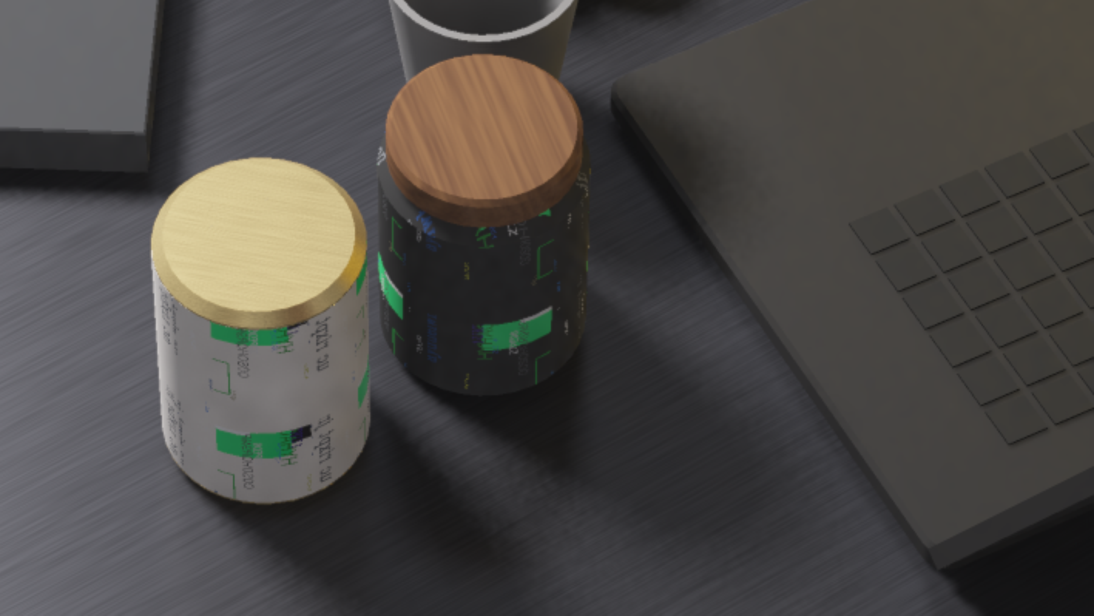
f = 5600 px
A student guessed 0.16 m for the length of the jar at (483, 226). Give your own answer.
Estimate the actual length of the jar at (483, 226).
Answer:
I'd put the jar at (483, 226) at 0.13 m.
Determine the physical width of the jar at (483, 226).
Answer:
Something like 0.07 m.
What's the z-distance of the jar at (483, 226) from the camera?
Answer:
About 1.93 m from the camera.
